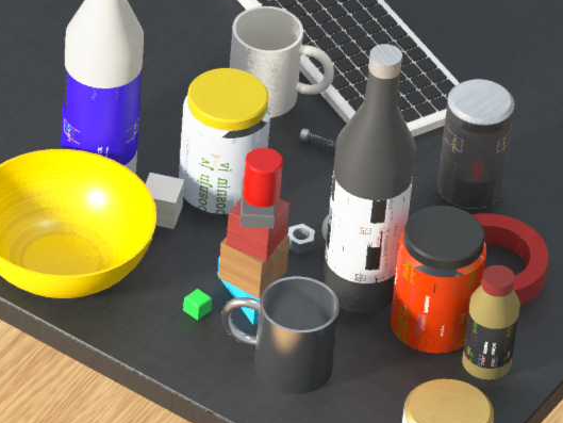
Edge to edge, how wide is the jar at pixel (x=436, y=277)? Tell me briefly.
The jar at pixel (x=436, y=277): about 8 cm.

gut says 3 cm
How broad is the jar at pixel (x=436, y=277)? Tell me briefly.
I'd say 8 cm.

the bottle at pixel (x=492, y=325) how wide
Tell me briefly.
It measures about 5 cm.

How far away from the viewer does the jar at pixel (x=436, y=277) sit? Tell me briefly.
About 409 cm.

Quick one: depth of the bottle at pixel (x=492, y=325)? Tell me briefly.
Maybe 409 cm.

